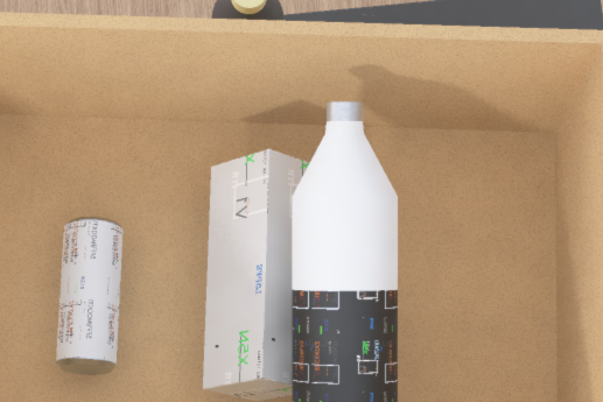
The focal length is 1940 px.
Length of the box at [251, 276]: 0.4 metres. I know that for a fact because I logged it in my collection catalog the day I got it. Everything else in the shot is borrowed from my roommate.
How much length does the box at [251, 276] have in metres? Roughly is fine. 0.4 metres
